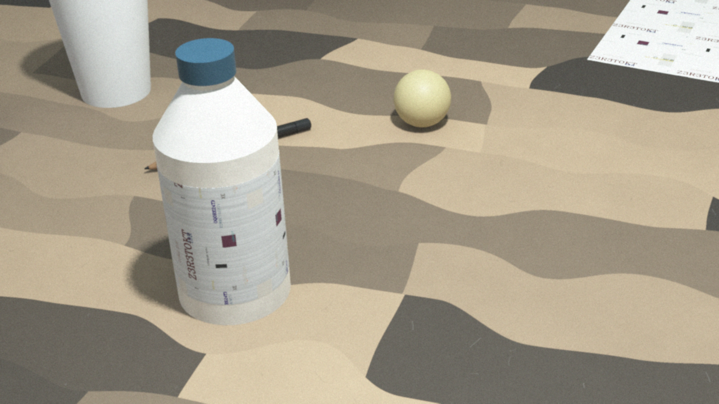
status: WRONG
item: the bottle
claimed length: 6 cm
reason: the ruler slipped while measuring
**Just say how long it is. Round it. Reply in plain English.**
I make the bottle about 16 cm.

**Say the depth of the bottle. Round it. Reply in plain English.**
About 53 cm from the camera.

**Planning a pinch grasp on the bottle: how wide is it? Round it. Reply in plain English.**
My estimate is 7 cm.

